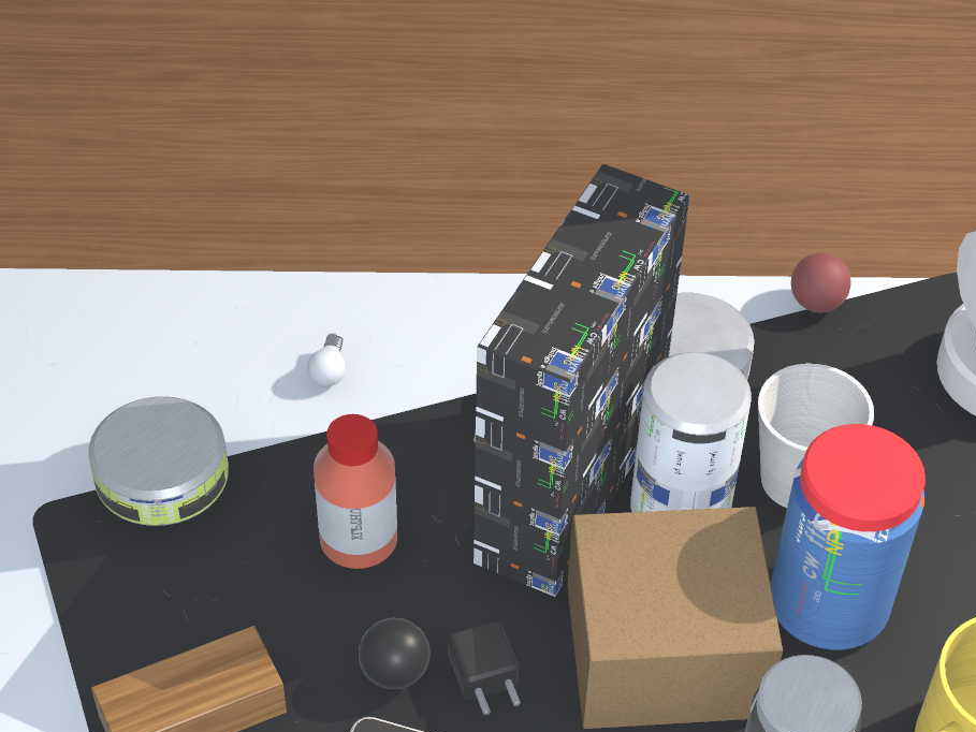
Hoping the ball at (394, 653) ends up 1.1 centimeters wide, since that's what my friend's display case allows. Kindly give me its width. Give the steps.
Depth: about 116.4 cm
Opposite edges: (359, 653), (428, 653)
Size in the image = 428 - 359 = 69 px
Focal length: about 1960 px
Physical size = depth * size in the image / focal length = 116.4 * 69 / 1960 = 4.1 cm
